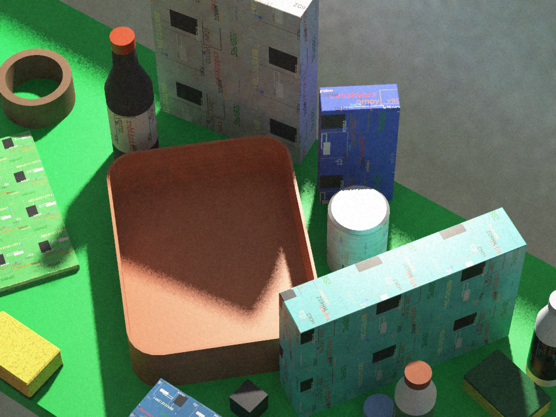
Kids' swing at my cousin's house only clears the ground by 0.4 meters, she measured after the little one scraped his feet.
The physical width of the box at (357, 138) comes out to 0.1 meters.
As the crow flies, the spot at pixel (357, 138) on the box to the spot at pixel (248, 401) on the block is 0.3 meters.
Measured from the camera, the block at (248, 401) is 1.9 meters away.
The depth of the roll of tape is 2.1 meters.
